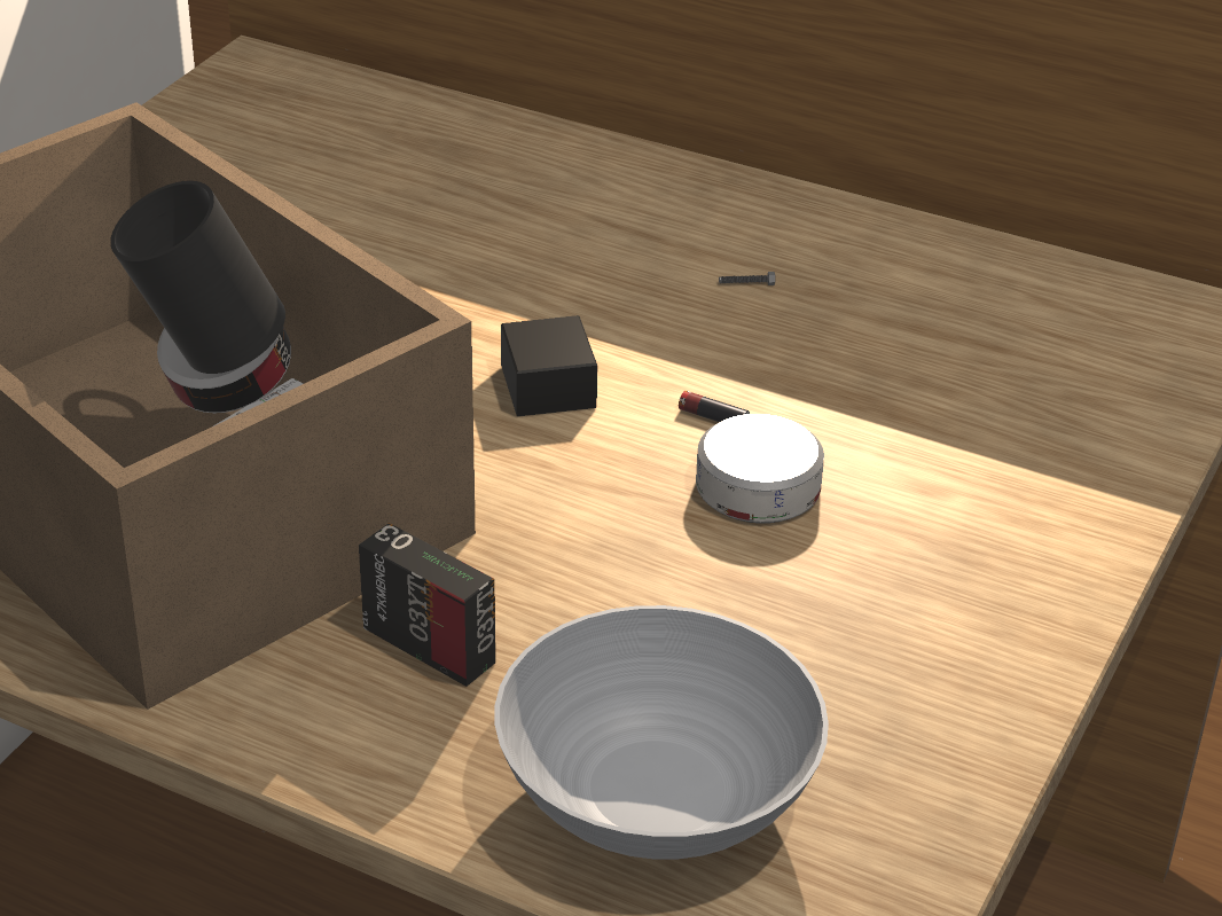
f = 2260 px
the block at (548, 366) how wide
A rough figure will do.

The block at (548, 366): about 7cm.

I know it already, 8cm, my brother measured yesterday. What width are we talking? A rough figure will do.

From what you told me, 8cm.

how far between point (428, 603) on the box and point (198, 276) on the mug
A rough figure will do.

Straight line: 30cm.

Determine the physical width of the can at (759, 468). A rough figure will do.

10cm

